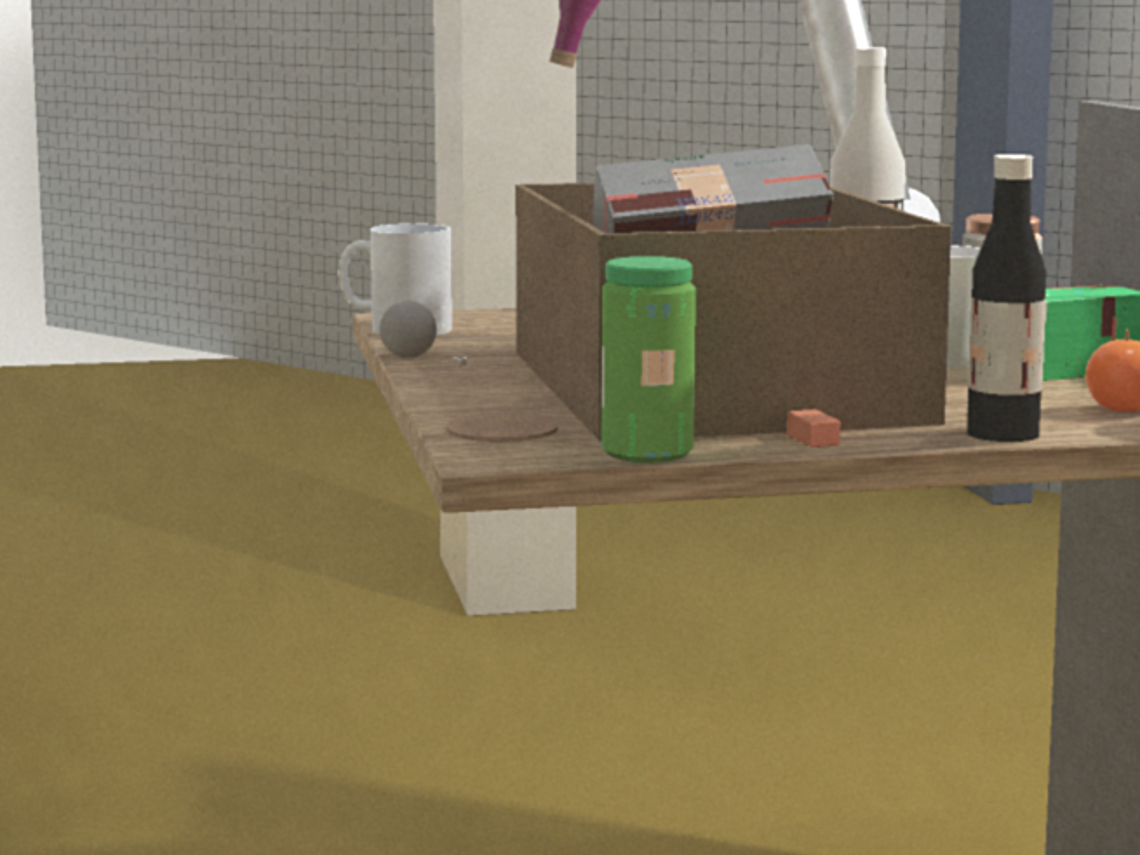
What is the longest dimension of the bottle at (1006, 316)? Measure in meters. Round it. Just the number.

0.2

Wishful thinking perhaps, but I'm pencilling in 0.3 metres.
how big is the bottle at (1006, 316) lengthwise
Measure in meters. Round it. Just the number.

0.2

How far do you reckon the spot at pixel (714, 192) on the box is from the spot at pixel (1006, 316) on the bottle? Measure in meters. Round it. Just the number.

0.3

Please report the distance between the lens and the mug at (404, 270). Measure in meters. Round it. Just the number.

2.1

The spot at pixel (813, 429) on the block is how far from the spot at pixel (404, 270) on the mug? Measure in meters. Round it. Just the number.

0.6

